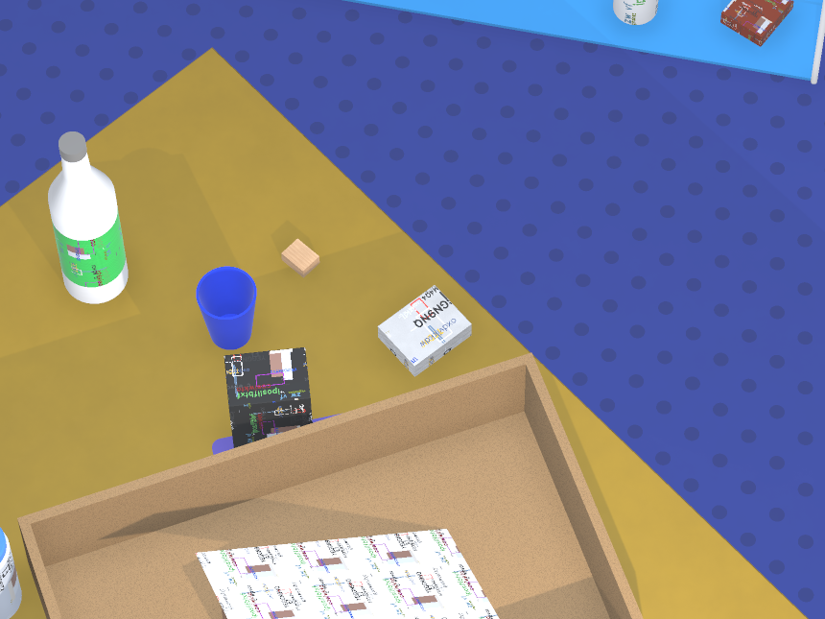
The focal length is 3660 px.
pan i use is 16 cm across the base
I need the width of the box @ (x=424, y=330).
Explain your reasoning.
Distance ~ 421.9 cm
Edge pixels: (393, 353), (456, 307)
Apparent span = sqrt((456 - 393)**2 + (353 - 307)**2) = 78 px
Physical span = distance * apparent span / focal length = 421.9 * 78 / 3660 = 9.0 cm
